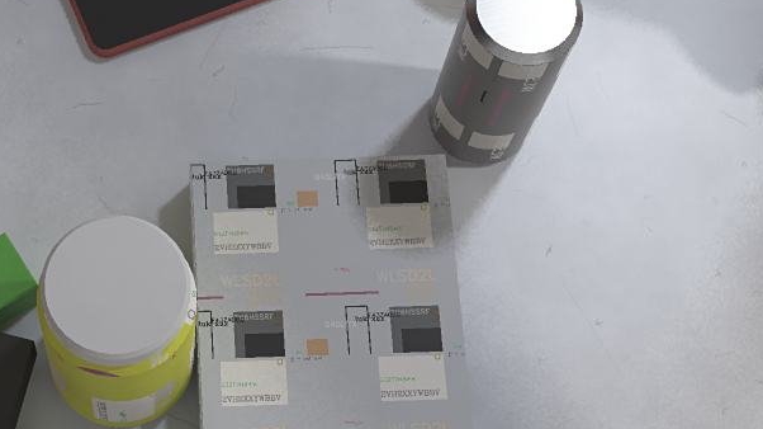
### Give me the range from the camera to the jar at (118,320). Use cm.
Approximately 76.1 centimeters.

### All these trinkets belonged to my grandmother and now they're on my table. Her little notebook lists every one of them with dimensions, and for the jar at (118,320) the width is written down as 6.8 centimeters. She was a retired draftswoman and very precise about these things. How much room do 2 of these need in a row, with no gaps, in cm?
It works out to 13.6 centimeters.

